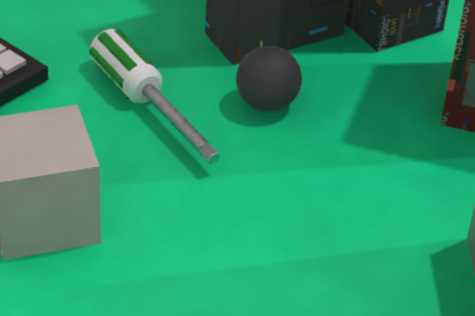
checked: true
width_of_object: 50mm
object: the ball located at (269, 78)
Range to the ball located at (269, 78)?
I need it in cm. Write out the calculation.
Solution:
Actual span = 5.0 cm (as stated)
Edges: (236, 79), (301, 79)
Span in the image = 301 - 236 = 65 px
Focal length ~ 1350 px
Depth = focal length * actual span / span in the image = 1350 * 5.0 / 65 = 103.8 cm
